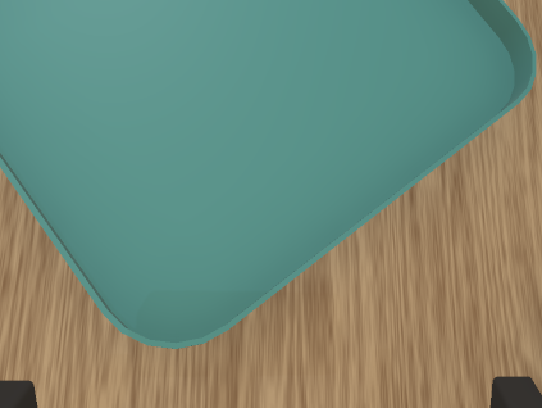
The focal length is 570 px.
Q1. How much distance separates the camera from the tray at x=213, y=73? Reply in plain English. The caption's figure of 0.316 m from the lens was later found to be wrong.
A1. 0.252 m from the camera.

